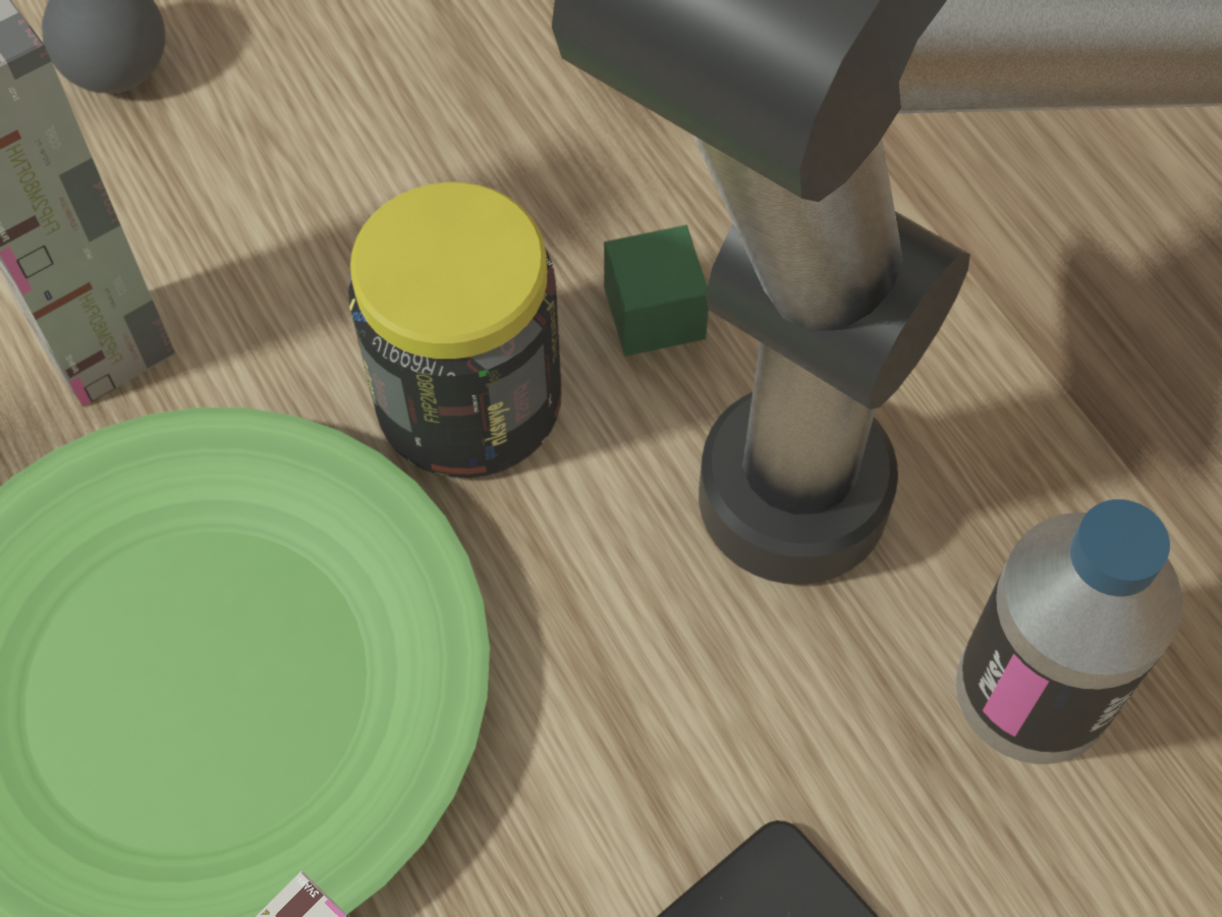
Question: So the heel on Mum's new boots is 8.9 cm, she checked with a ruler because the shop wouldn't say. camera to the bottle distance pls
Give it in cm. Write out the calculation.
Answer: Actual size ~ 6.1 cm
Opposite edges: (1000, 575), (1141, 681)
Size in pixels = sqrt((1141 - 1000)**2 + (681 - 575)**2) = 176 px
Focal length ~ 1730 px
Distance from the camera = focal length * actual size / size in pixels = 1730 * 6.1 / 176 = 60.0 cm
